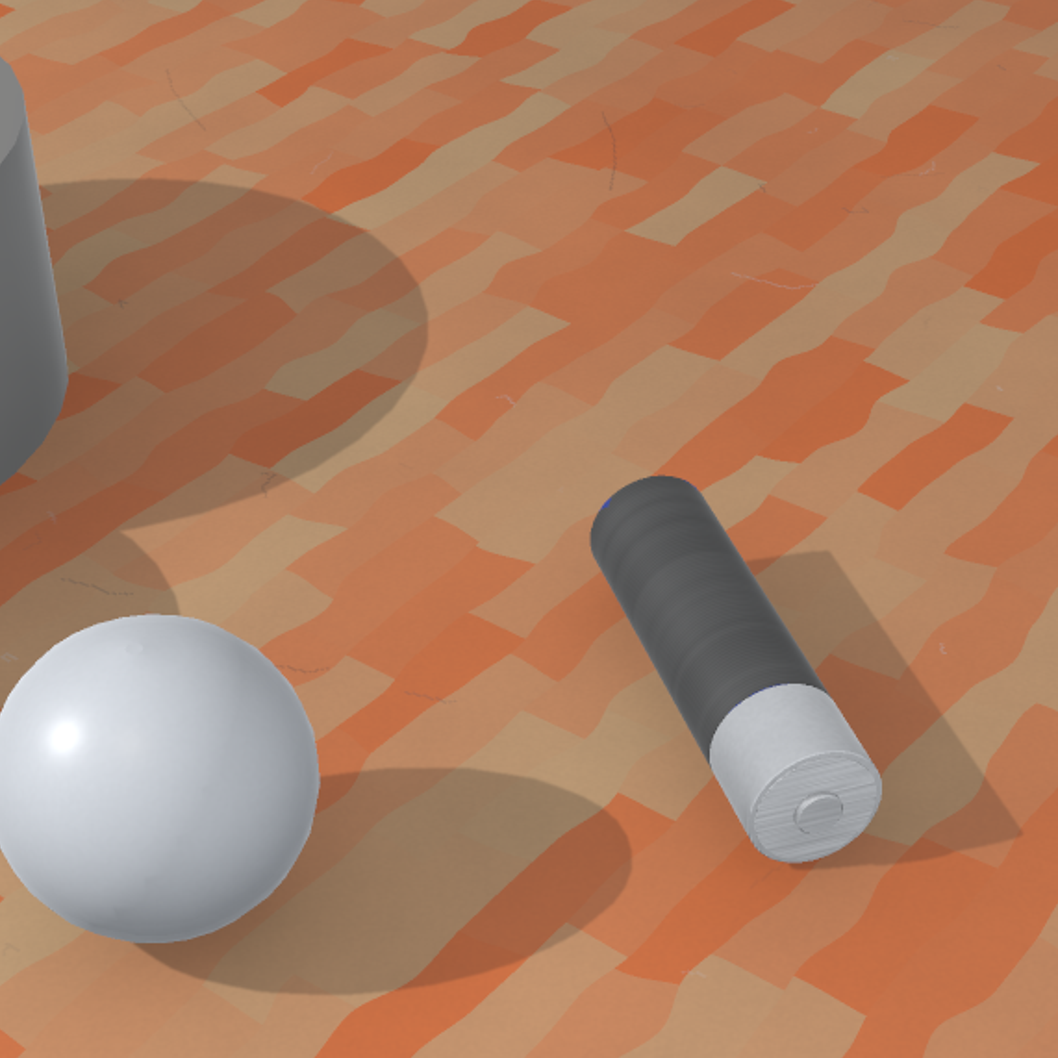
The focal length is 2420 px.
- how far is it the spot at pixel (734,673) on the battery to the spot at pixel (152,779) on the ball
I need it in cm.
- 7.9 cm.
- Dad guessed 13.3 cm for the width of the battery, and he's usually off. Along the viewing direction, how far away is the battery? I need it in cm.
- 31.4 cm.
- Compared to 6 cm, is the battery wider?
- No.
